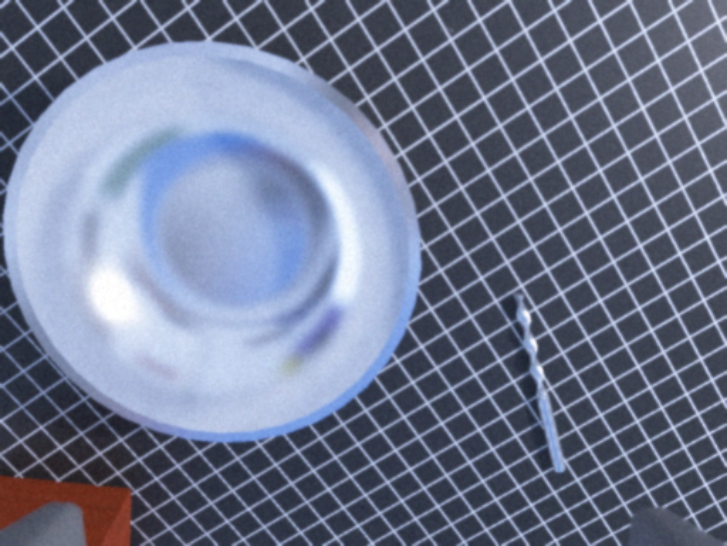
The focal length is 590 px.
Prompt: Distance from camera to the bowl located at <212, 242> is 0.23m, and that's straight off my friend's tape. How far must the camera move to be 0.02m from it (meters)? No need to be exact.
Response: 0.21m.

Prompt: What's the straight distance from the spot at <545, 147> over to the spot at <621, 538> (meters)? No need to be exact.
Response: Approx. 0.19m.

